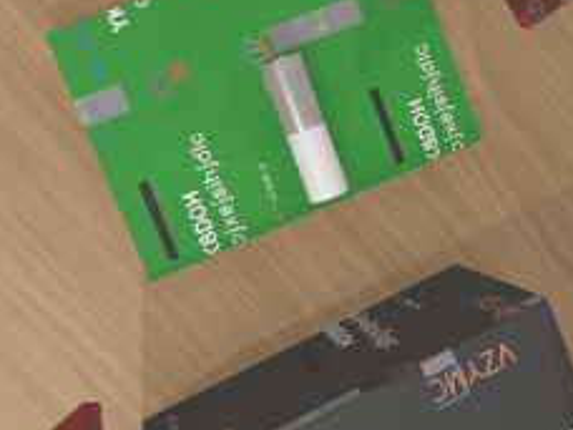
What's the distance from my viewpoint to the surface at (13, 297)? About 331 millimetres
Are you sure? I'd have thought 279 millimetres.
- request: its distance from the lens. About 331 millimetres
